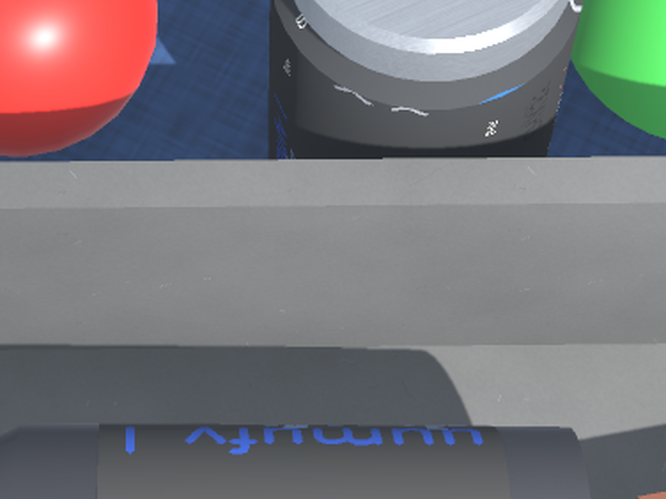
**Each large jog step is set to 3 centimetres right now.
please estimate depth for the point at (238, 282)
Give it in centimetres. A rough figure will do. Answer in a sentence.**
It's 52 centimetres away.

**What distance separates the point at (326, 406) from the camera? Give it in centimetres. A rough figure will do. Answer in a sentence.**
It's roughly 55 centimetres from the lens.

